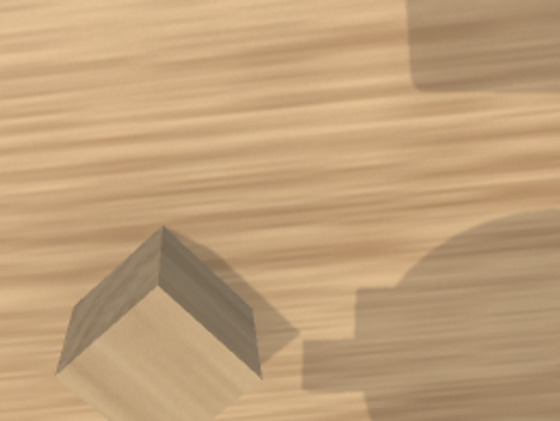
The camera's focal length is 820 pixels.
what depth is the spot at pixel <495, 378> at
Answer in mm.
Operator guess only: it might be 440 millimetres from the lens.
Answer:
228 millimetres.
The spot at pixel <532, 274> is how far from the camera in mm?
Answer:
I'd say 217 millimetres.
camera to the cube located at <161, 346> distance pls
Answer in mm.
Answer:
Looks like 177 millimetres.
